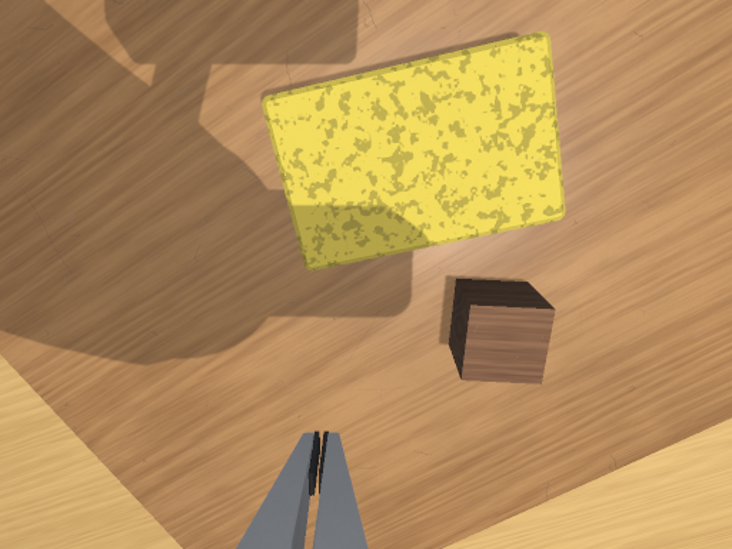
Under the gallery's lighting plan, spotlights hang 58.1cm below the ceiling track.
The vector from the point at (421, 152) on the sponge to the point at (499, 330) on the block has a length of 7.6cm.
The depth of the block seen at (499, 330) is 18.5cm.
